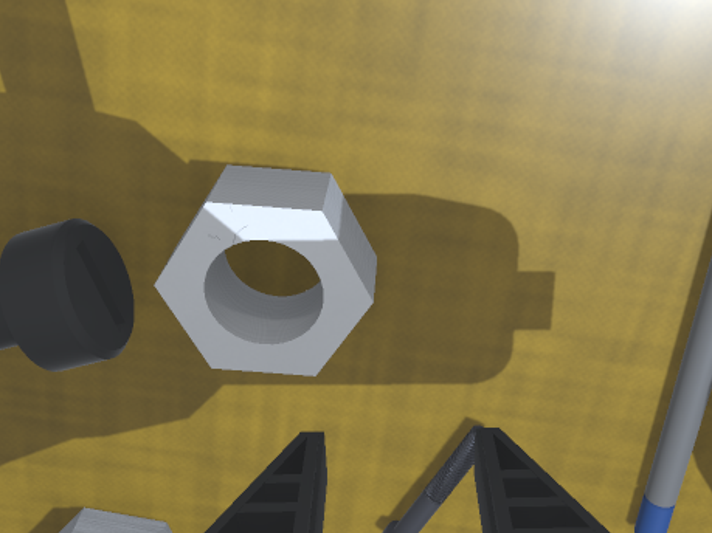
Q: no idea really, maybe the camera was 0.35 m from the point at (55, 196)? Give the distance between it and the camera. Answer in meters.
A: 0.186 m
